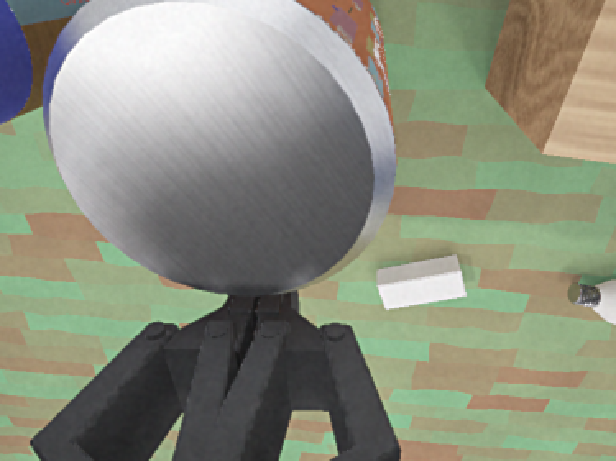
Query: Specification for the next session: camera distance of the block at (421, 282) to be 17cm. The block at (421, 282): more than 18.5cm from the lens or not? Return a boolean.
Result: true
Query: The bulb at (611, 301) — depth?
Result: roughly 20.4cm
